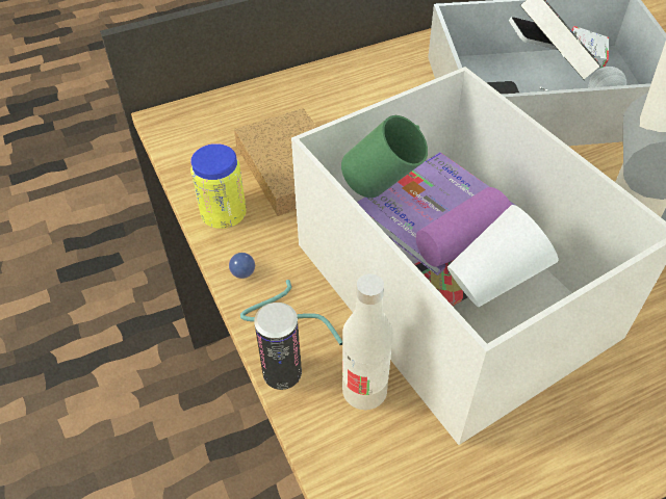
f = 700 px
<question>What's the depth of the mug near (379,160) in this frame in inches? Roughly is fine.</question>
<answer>It's 35 inches away.</answer>
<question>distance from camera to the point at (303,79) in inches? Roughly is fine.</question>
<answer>Approximately 55 inches.</answer>
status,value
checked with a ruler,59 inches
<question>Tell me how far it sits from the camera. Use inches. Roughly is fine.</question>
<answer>According to the information above, 59 inches.</answer>
